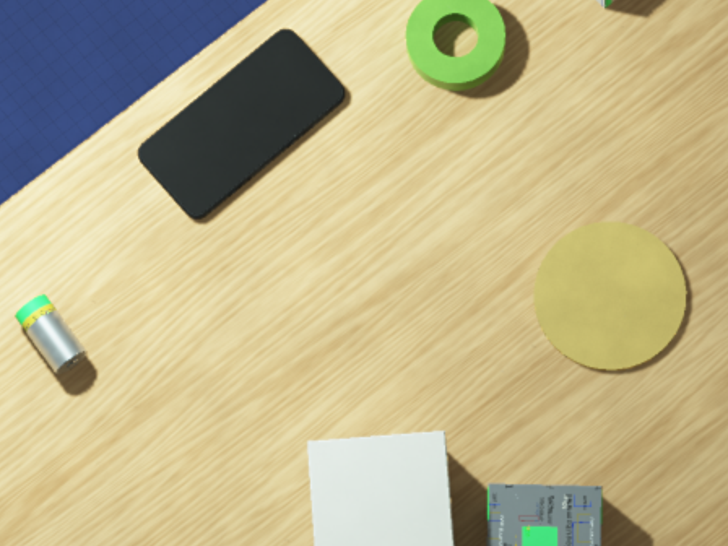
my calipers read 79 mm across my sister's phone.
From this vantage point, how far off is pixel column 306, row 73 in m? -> 3.14 metres
